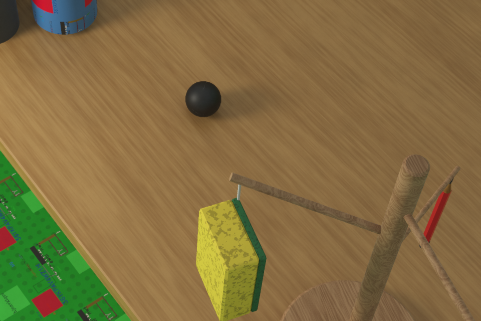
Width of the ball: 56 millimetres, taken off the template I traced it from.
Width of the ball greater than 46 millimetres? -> Yep
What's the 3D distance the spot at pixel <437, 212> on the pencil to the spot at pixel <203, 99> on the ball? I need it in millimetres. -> Approx. 435 millimetres
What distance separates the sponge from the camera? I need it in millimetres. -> Approx. 1059 millimetres
